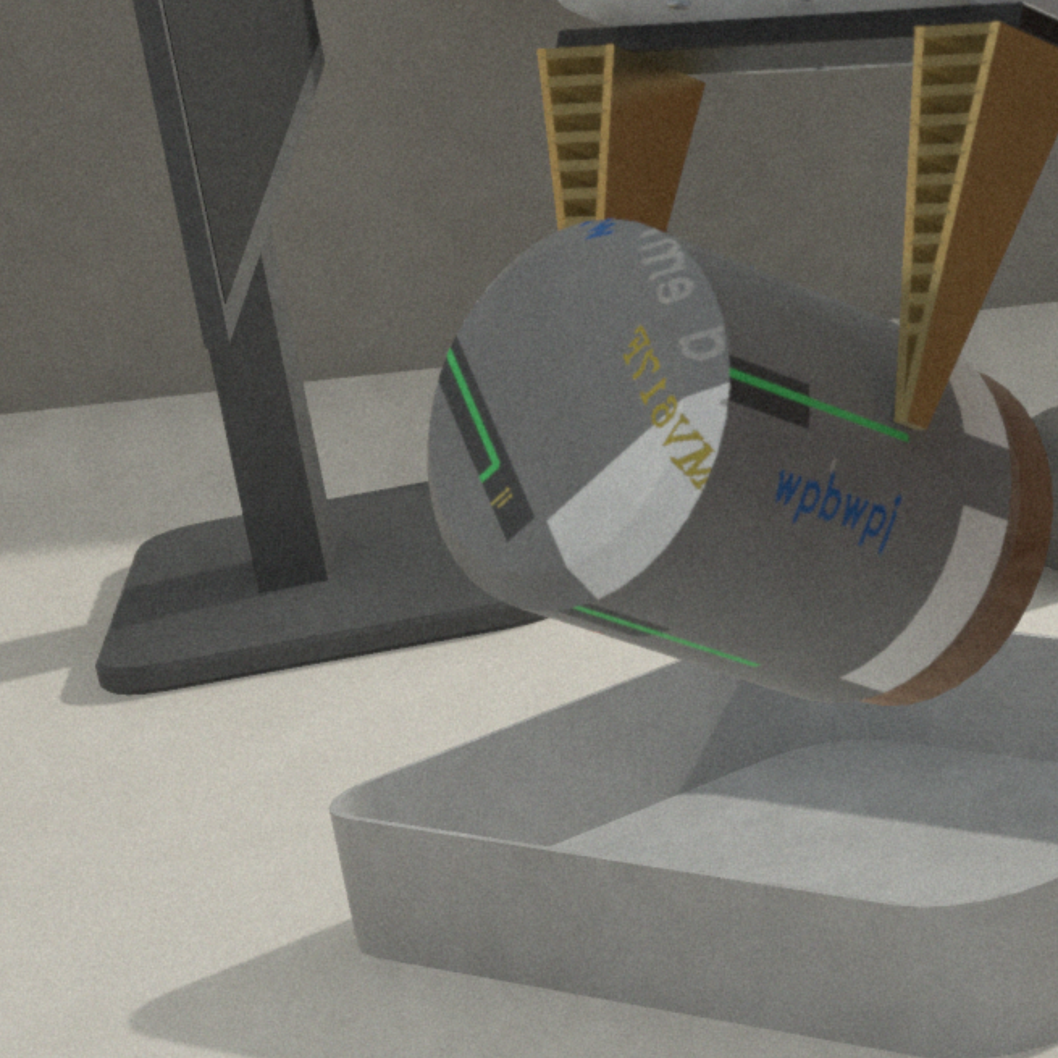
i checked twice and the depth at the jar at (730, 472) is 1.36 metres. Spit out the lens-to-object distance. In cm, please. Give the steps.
Depth: about 136.0 cm, as given
So the depth is 136.0 cm.
